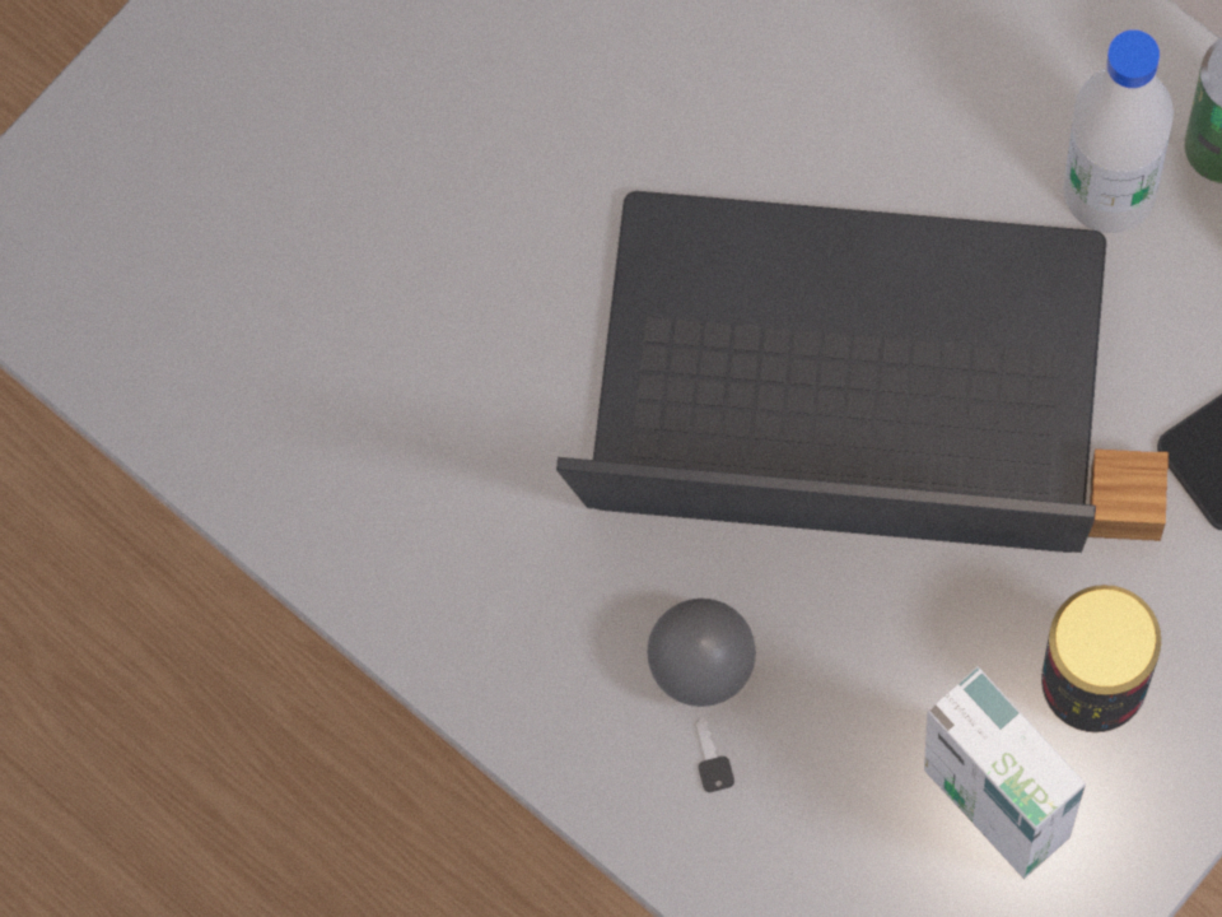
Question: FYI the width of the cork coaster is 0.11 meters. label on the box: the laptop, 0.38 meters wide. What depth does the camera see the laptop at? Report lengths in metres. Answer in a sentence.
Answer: The depth is 2.84 meters.

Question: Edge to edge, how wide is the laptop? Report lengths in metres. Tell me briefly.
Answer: According to the information above, 0.38 meters.

